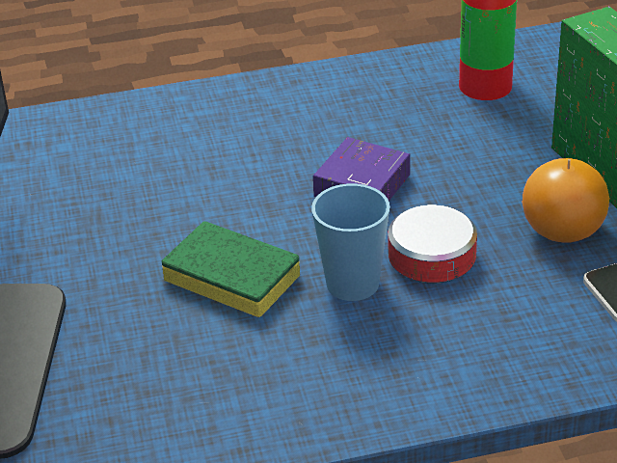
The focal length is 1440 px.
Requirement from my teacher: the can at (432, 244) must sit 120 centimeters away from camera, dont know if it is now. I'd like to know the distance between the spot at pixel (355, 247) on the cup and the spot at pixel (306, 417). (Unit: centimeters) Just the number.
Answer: 17
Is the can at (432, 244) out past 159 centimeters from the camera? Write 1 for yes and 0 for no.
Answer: 0
